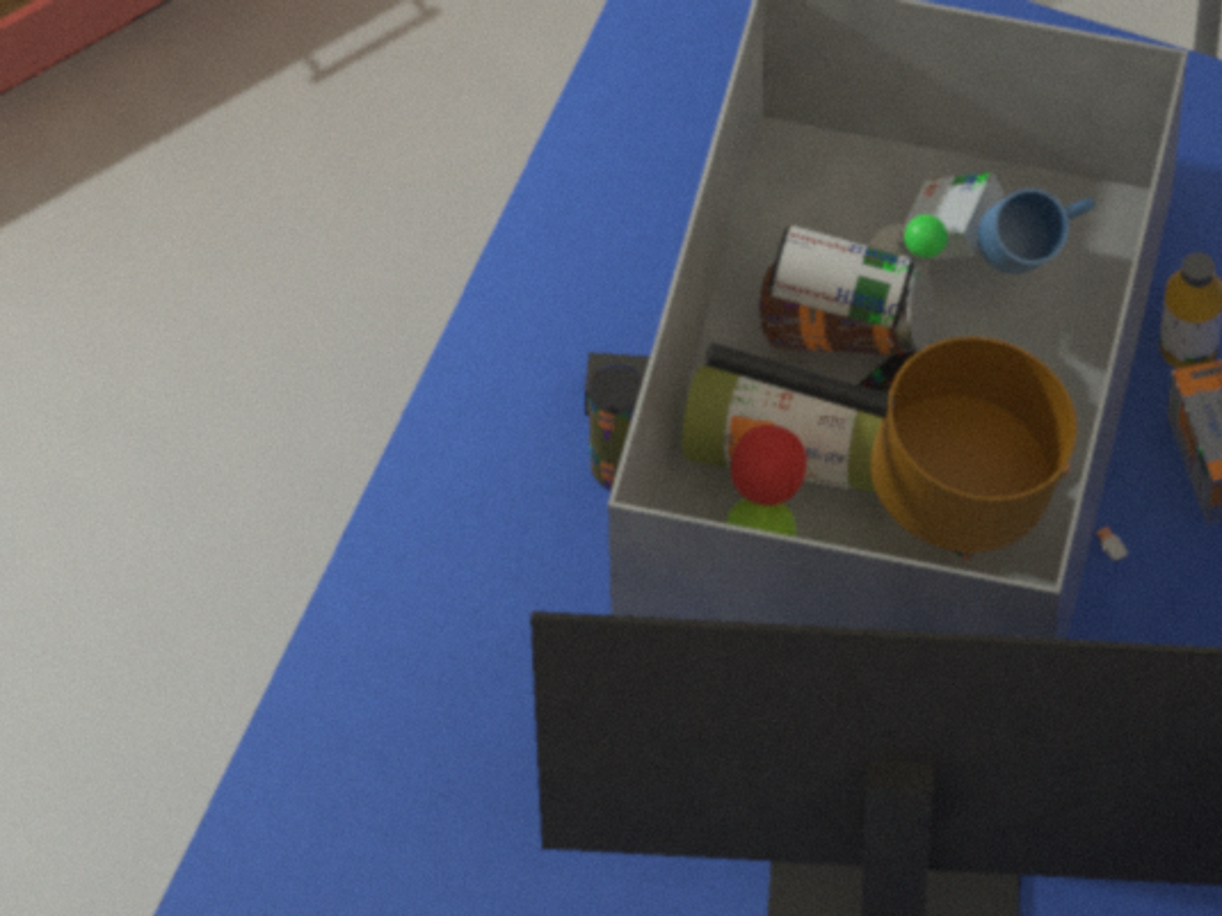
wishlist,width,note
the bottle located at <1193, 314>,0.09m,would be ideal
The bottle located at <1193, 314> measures 0.05m across.
